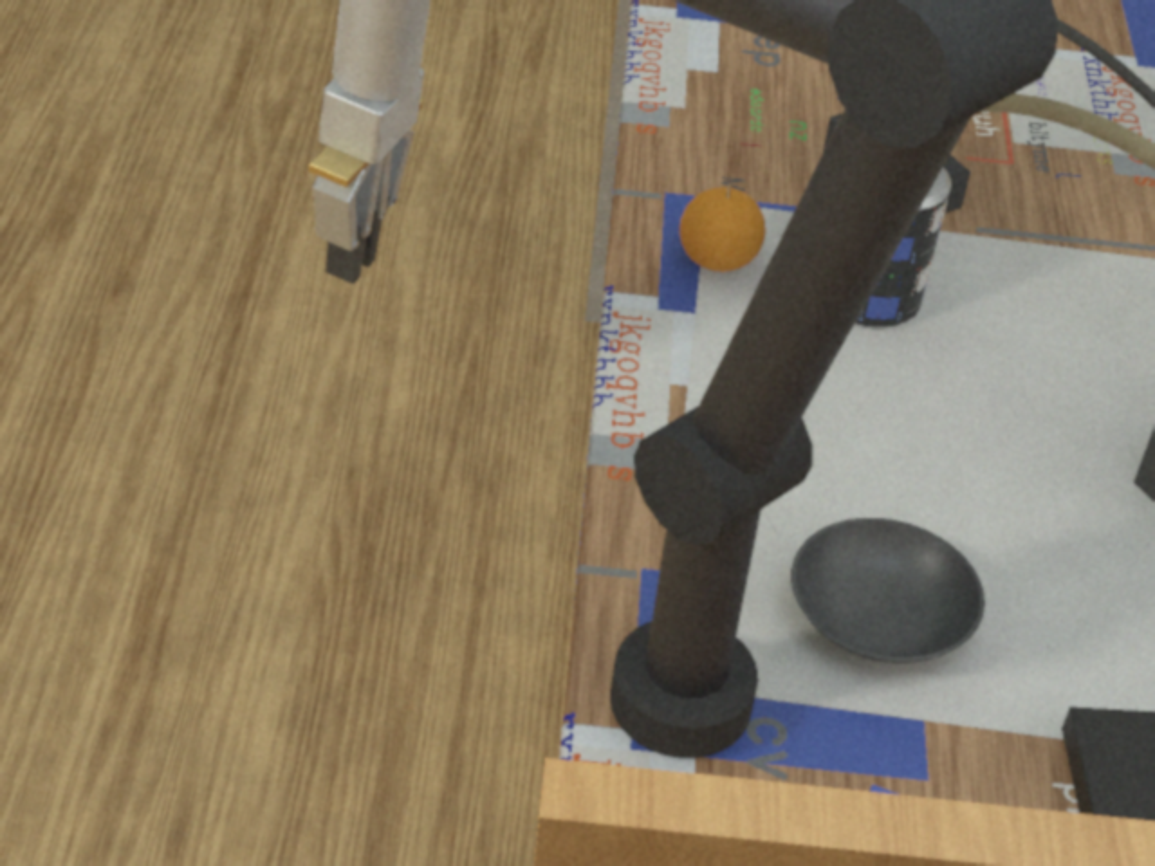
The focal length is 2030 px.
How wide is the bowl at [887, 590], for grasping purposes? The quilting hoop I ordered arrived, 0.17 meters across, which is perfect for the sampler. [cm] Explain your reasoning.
Distance: about 119.9 cm
Edge pixels: (793, 590), (982, 590)
Apparent size = 982 - 793 = 189 px
Physical size = distance * apparent size / focal length = 119.9 * 189 / 2030 = 11.2 cm
